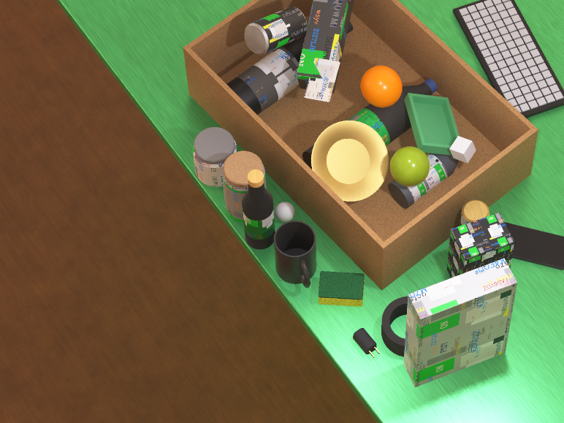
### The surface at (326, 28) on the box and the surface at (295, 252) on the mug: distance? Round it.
46 cm.

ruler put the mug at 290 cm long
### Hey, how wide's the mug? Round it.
8 cm.

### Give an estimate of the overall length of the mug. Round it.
It looks closer to 12 cm, so I'd double-check that 290 cm.

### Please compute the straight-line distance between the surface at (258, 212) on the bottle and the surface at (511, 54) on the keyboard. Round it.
69 cm.

